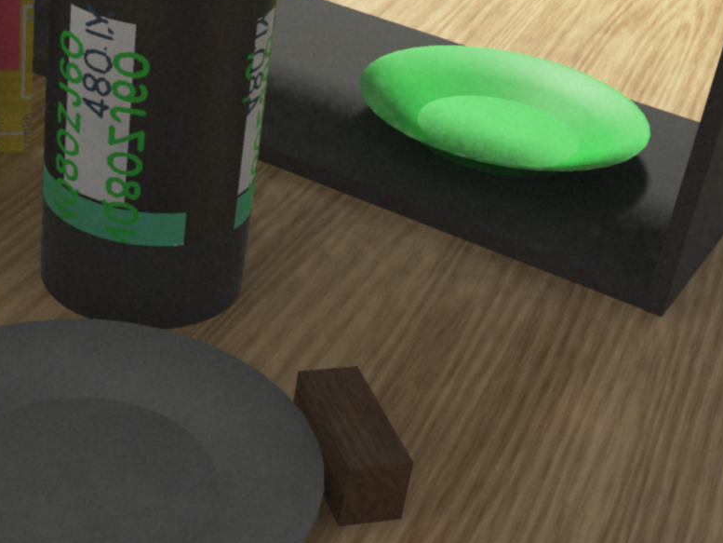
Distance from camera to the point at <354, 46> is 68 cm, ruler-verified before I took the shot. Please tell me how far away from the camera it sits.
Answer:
68 cm
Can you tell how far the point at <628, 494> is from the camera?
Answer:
~41.9 cm
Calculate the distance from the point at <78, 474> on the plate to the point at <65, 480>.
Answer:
~0.4 cm
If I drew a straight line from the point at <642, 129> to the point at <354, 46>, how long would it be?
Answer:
~15.6 cm
